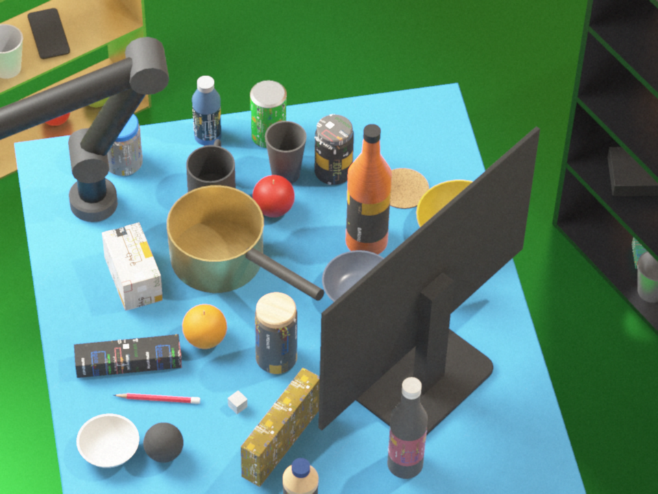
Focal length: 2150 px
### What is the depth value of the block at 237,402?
Approx. 11.9 feet.

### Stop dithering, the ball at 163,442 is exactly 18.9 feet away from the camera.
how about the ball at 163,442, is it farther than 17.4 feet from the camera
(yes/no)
Yes.

